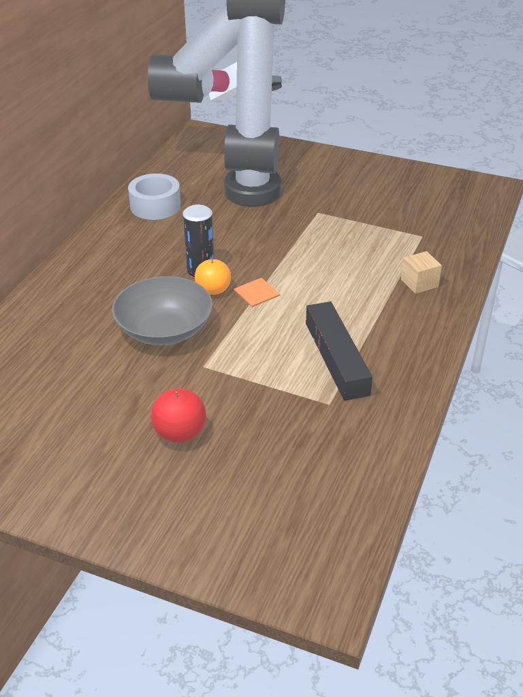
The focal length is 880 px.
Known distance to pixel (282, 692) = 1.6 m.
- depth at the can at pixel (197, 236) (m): 1.3
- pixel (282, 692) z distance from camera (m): 1.6
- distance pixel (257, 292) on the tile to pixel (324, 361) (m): 0.2
